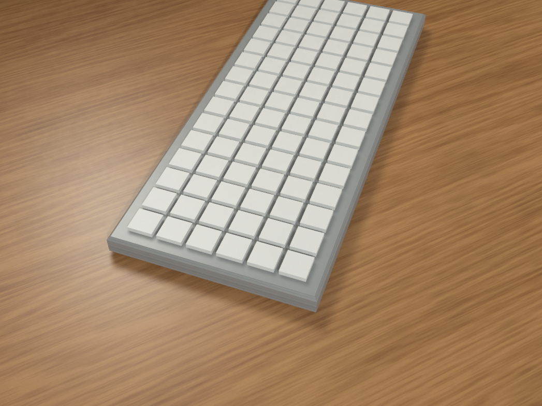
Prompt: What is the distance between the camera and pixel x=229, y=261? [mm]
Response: 402

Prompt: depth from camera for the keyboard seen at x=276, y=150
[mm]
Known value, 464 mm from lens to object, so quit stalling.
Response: 464

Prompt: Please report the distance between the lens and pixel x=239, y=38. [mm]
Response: 577

